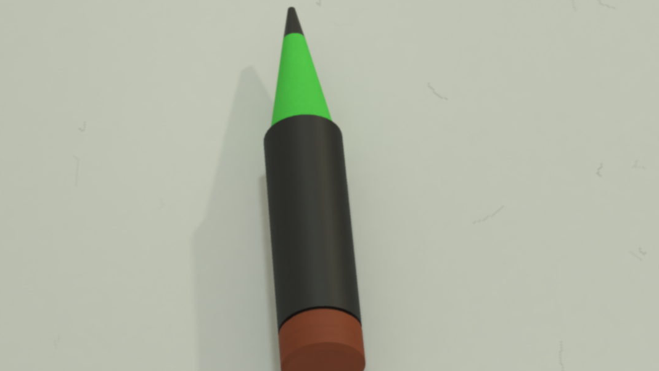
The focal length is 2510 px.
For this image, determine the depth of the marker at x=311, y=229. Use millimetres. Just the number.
527
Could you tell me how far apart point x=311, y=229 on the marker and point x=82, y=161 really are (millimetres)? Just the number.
65
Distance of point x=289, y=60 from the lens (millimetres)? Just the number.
563
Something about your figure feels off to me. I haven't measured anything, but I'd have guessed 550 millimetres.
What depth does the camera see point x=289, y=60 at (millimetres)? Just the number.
563
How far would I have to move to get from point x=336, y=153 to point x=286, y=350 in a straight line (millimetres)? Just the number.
53
